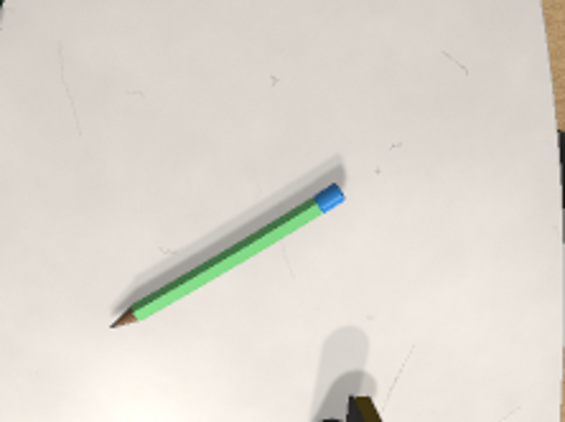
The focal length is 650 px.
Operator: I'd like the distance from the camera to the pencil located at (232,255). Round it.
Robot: about 27 cm
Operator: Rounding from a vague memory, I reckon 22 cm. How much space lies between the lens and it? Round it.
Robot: about 27 cm
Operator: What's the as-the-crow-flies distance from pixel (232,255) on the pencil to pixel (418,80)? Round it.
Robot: about 11 cm
